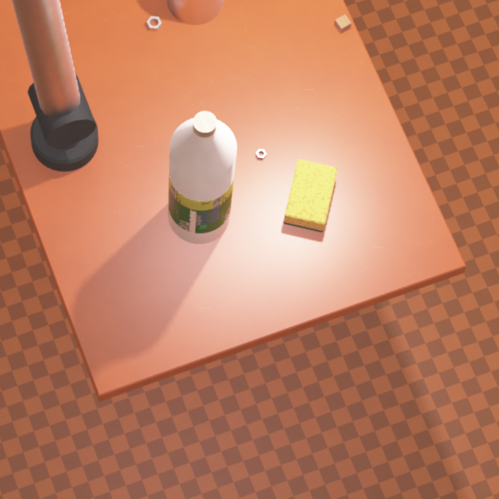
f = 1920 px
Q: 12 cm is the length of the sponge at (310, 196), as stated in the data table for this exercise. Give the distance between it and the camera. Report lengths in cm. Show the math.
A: Physical size ≈ 12.0 cm (from the question)
Endpoints: (303, 227), (317, 163)
Size in the image = √((317 - 303)² + (227 - 163)²) = 66 px
Depth = focal length · physical size / size in the image = 1920 · 12.0 / 66 = 349.1 cm
